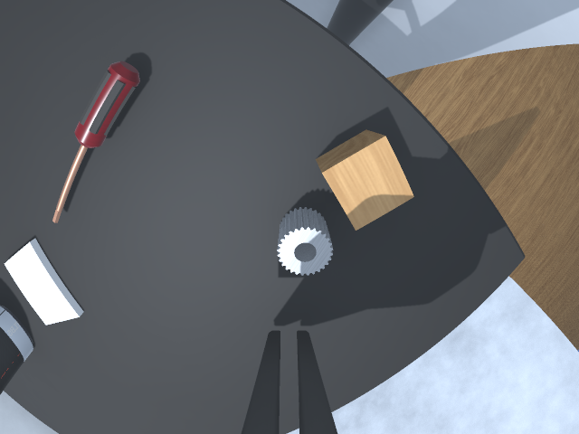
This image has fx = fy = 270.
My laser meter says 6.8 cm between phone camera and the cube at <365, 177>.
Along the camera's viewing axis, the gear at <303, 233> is 7.7 cm out.
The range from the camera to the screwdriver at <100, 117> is 6.8 cm.
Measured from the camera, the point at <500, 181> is 77.9 cm away.
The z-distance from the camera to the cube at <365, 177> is 6.8 cm.
